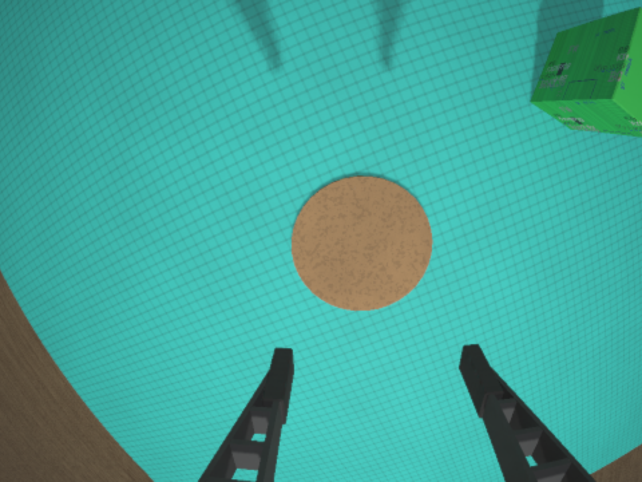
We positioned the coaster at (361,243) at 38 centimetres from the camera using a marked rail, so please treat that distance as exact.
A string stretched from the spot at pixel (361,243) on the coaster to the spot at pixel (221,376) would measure 24.4 centimetres.
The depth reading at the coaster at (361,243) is 38 centimetres.
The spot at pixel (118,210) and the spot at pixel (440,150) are 34.9 centimetres apart.
